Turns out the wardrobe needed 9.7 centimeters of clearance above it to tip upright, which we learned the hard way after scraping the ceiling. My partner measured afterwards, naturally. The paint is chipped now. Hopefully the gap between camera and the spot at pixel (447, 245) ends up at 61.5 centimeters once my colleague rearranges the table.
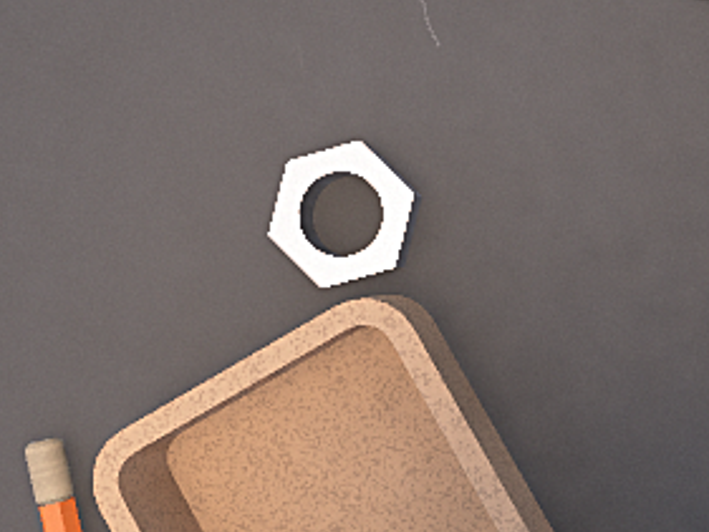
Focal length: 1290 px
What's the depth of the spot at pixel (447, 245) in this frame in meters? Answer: 0.262
